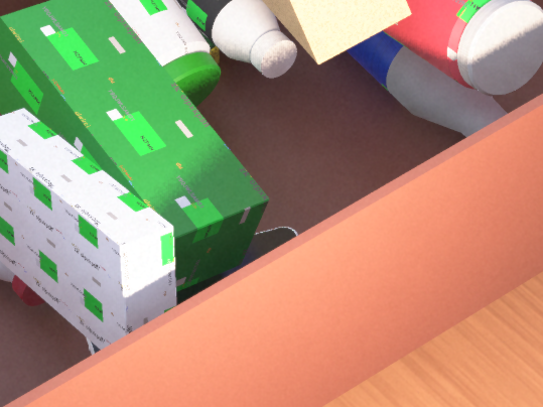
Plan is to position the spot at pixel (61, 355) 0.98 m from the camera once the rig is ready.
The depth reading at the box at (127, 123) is 1.61 m.
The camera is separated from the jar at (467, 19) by 1.62 m.
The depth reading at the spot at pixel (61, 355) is 1.64 m.
